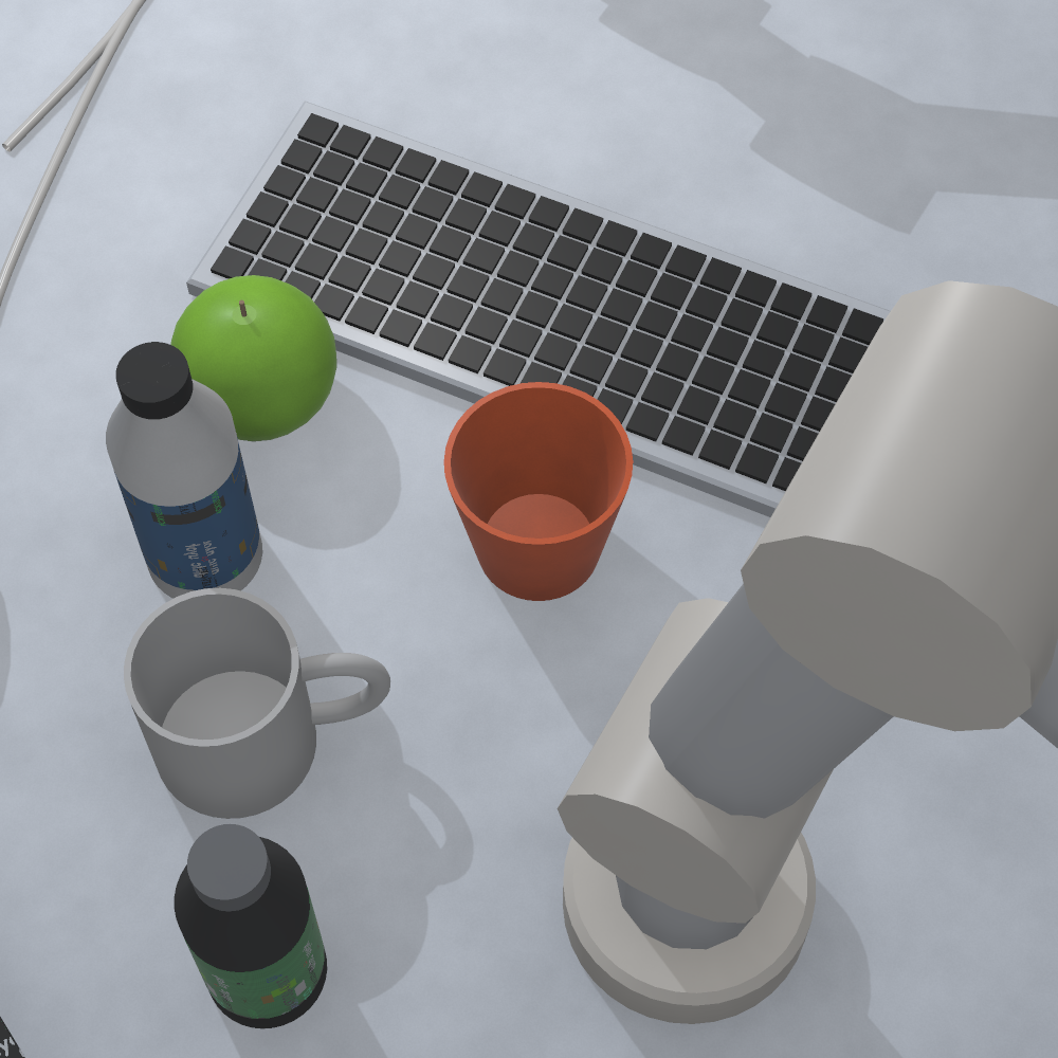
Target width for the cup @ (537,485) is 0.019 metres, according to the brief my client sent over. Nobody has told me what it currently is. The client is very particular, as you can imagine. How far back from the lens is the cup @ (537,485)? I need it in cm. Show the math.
Physical span ≈ 8.2 cm
Opposite edges: (446, 451), (614, 521)
Span in the image = √((614 − 446)² + (521 − 451)²) = 182 px
Focal length ≈ 2120 px
Distance = focal length × physical span ÷ span in the image = 2120 × 8.2 ÷ 182 = 95.5 cm
